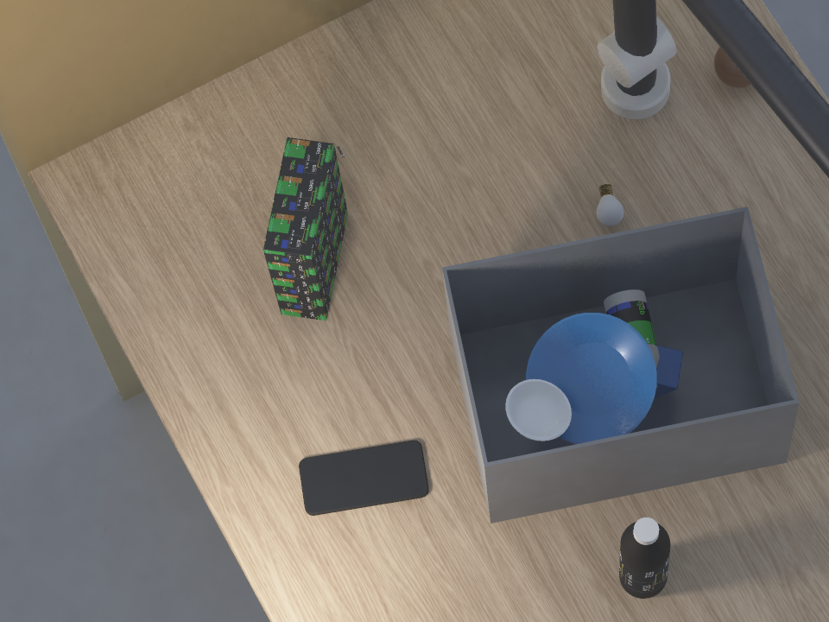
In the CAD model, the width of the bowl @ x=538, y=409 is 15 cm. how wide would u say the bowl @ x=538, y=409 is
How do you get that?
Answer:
True size ≈ 15.0 cm (given)
Answer: 15.0 cm
